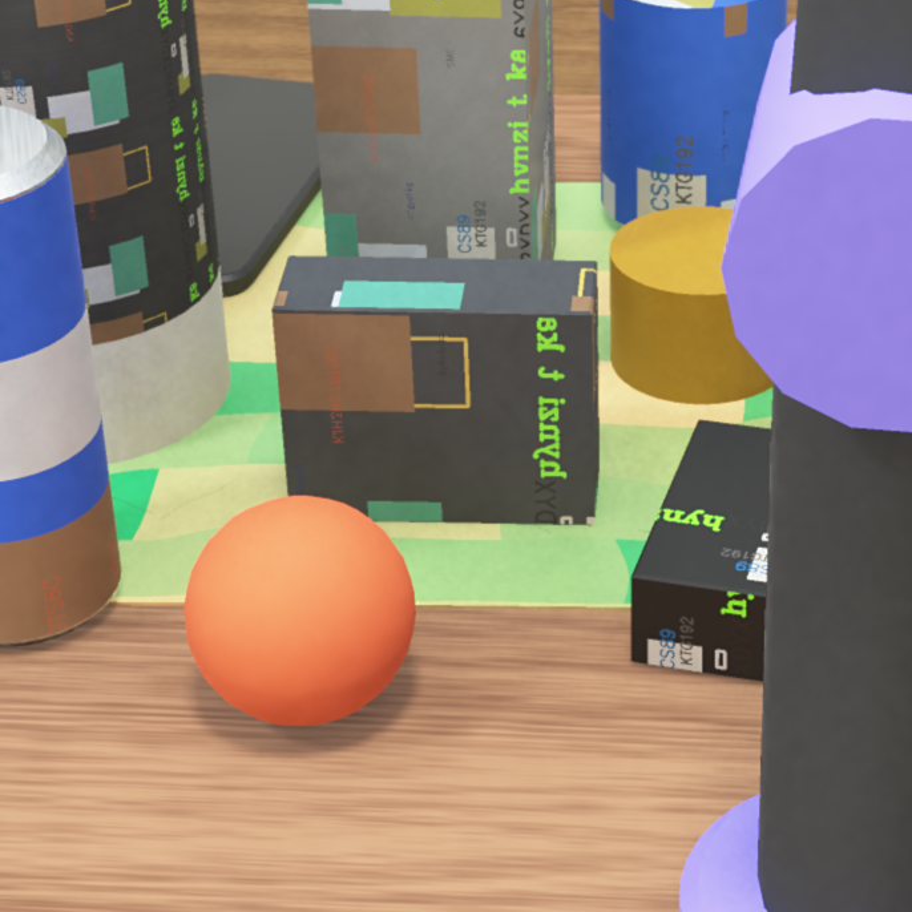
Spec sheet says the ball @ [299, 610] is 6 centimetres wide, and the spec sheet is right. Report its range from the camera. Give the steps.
Actual size = 6.0 cm (given)
Edge pixels: (218, 692), (381, 529)
Size in the image = sqrt((381 - 218)**2 + (692 - 529)**2) = 231 px
Focal length ~ 2560 px
Distance from the camera = focal length * actual size / size in the image = 2560 * 6.0 / 231 = 66.5 cm
